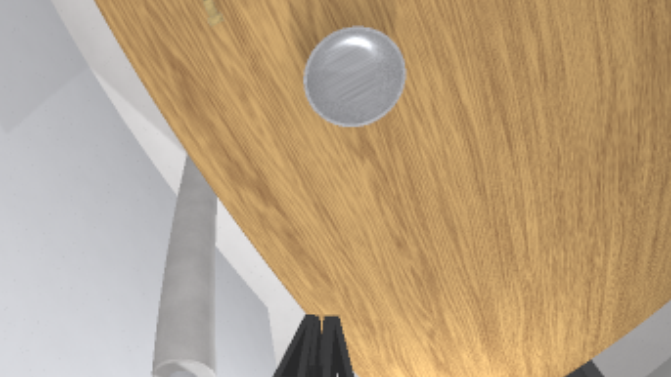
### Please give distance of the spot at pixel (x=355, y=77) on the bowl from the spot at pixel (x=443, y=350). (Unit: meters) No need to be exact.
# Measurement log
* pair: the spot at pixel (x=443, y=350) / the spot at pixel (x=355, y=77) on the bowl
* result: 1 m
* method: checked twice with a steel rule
1

